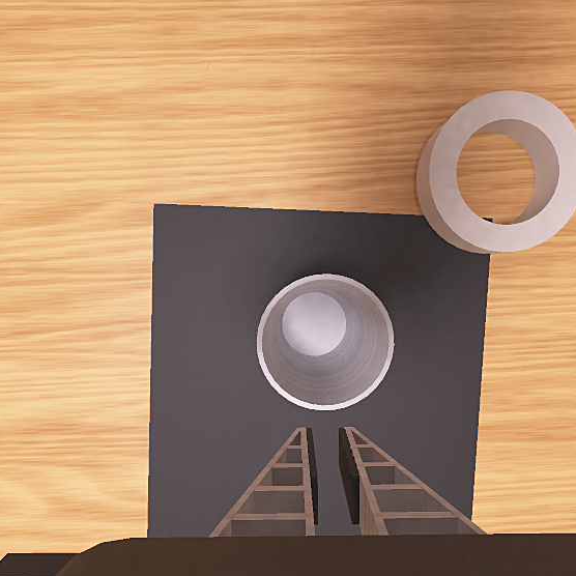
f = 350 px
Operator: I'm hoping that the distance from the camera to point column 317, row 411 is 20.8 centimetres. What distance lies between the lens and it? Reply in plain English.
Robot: The depth of point column 317, row 411 is 28.4 centimetres.
